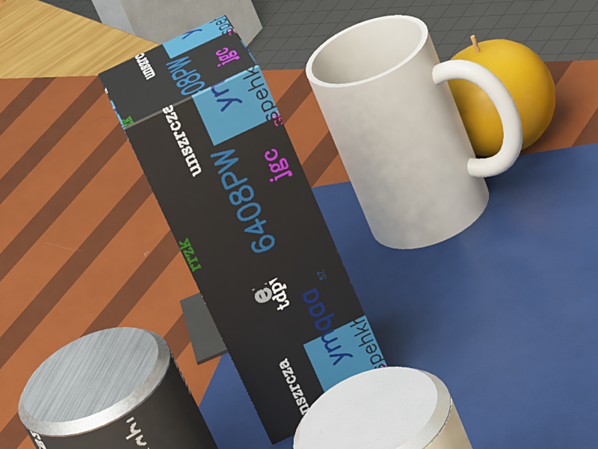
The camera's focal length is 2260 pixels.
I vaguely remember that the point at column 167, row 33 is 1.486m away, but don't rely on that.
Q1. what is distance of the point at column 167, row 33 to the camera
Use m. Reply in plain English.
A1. Measured from the camera, the point at column 167, row 33 is 2.954m away.

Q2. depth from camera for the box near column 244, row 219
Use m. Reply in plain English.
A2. The distance between the lens and the box near column 244, row 219 is 1.053m.

